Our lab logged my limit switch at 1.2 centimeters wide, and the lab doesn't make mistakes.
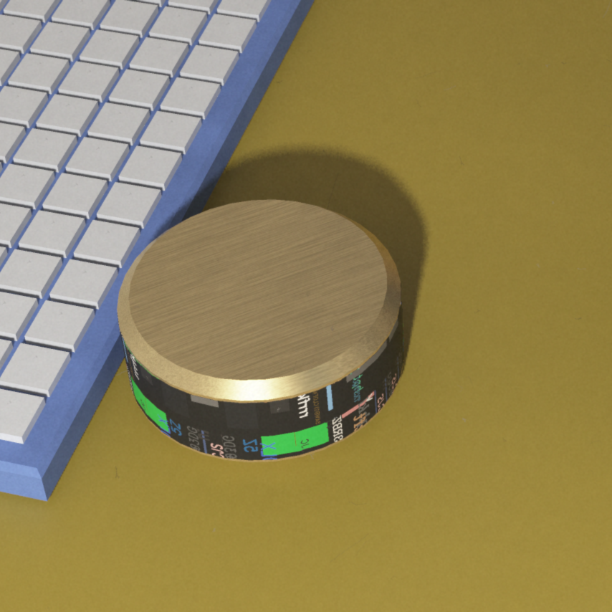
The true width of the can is 8 centimeters.
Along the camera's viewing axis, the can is 57 centimeters out.
